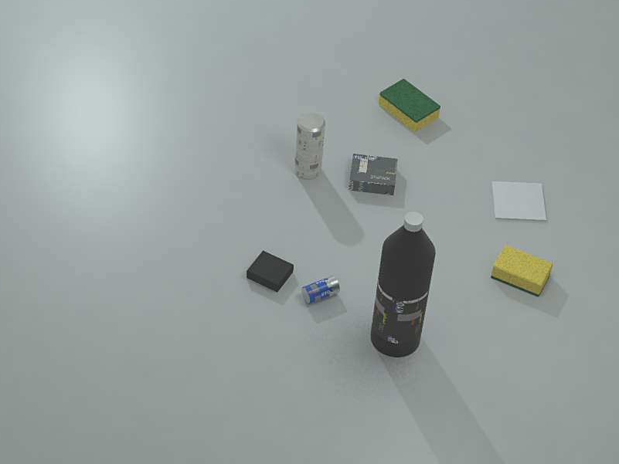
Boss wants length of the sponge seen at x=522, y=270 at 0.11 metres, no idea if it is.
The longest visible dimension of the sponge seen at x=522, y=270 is 0.1 metres.
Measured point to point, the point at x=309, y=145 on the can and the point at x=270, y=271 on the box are 0.27 metres apart.
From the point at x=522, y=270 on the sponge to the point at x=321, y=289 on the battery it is 0.37 metres.
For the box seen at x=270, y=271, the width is 0.07 metres.
